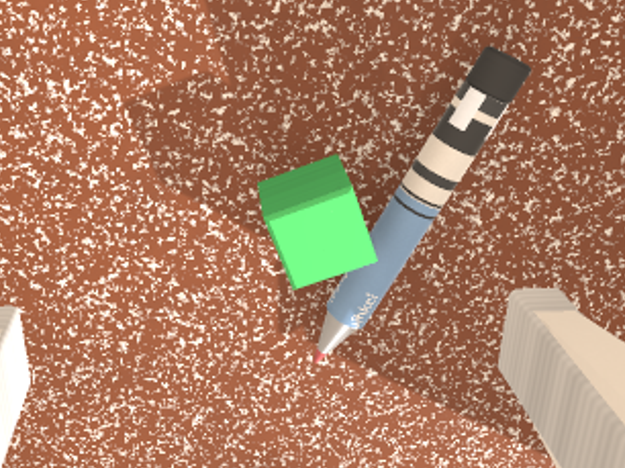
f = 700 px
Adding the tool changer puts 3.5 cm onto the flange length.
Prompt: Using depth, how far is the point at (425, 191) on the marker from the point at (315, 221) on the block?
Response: Approx. 4.2 cm

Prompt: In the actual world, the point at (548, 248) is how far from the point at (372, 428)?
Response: Approx. 10.5 cm

